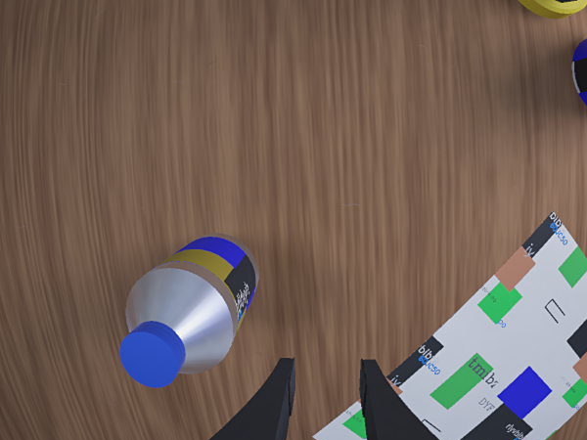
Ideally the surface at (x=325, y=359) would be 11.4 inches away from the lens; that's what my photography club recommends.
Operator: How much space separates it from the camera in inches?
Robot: 12.7 inches
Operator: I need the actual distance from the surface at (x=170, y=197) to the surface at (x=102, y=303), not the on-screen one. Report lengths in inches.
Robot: 4.7 inches
